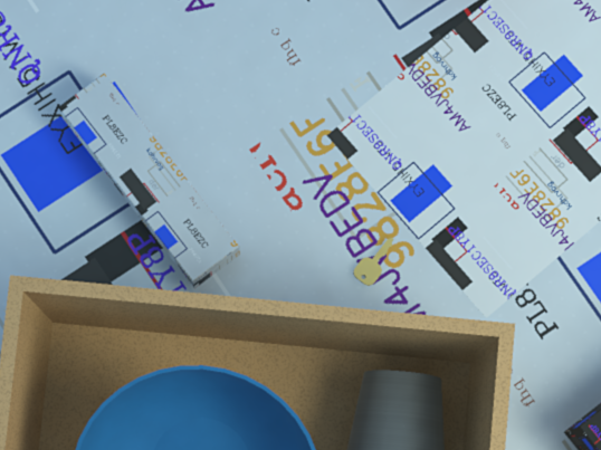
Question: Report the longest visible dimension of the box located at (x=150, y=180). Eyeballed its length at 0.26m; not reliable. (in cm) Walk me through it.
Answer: Depth ≈ 132.6 cm
Opposite edges: (80, 90), (218, 269)
Size in pixels = √((218 − 80)² + (269 − 90)²) = 226 px
Focal length ≈ 1580 px
True size = depth × size in pixels / focal length = 132.6 × 226 / 1580 = 19.0 cm
